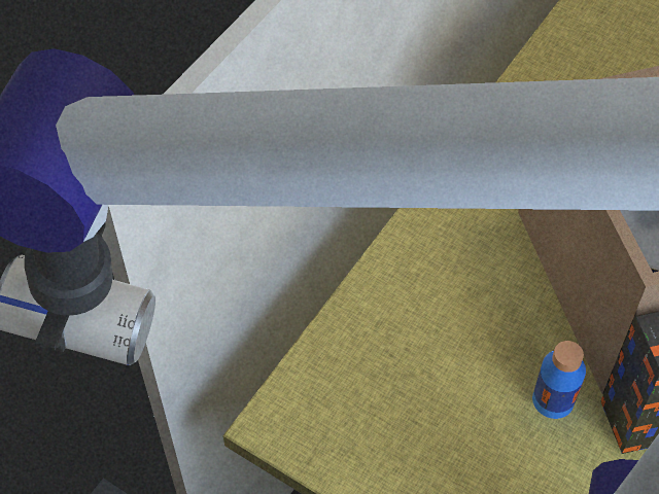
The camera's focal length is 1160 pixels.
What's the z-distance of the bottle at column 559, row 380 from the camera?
Maybe 1201 millimeters.
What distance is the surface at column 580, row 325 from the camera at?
Around 1298 millimeters.
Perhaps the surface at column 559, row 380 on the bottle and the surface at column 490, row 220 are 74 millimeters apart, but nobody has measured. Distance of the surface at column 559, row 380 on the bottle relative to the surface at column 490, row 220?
277 millimeters or so.
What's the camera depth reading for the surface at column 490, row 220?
1416 millimeters, roughly.
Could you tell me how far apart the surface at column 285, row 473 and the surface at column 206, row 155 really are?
Straight line: 619 millimeters.
